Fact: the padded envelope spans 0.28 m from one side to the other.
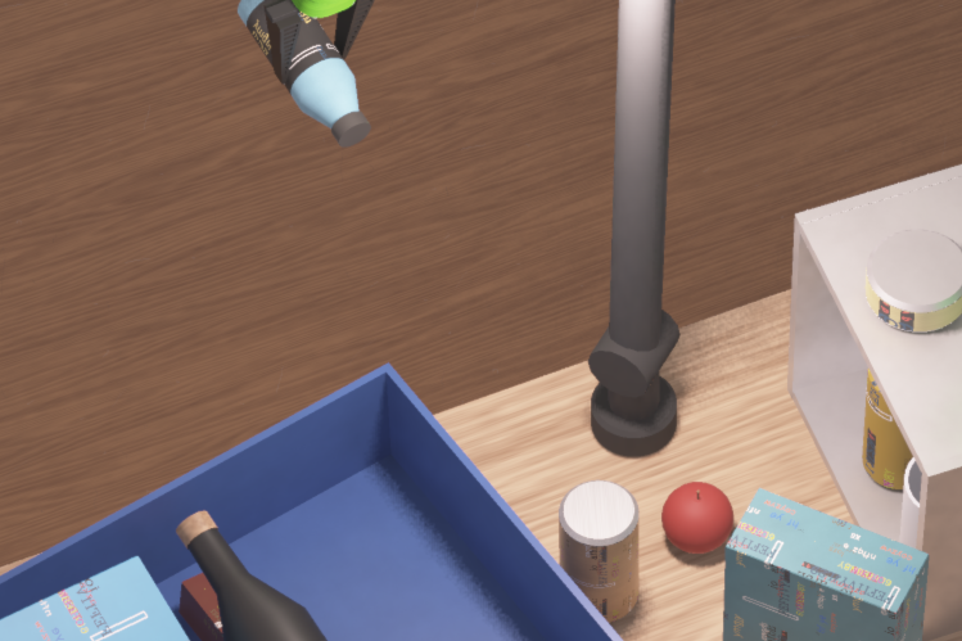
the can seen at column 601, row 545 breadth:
0.07 m
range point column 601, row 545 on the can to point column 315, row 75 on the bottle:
0.45 m
